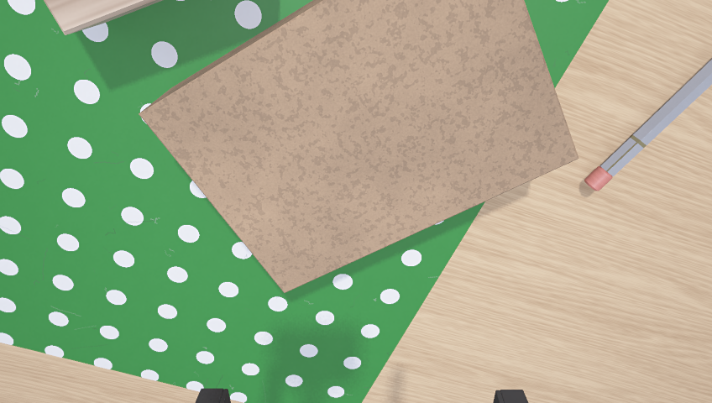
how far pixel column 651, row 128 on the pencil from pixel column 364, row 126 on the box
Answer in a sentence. Pixel column 651, row 128 on the pencil and pixel column 364, row 126 on the box are 150 mm apart.
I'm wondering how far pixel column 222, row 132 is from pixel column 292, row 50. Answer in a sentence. Between pixel column 292, row 50 and pixel column 222, row 132, the distance is 46 mm.
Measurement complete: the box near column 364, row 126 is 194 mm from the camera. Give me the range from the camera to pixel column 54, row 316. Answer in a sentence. In camera coordinates, pixel column 54, row 316 has a depth of 298 mm.
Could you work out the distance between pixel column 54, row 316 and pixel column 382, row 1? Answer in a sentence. The straight-line distance between pixel column 54, row 316 and pixel column 382, row 1 is 283 mm.
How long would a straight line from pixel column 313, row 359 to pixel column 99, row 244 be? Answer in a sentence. Measured point to point, pixel column 313, row 359 and pixel column 99, row 244 are 155 mm apart.
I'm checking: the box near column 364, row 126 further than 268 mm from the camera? no
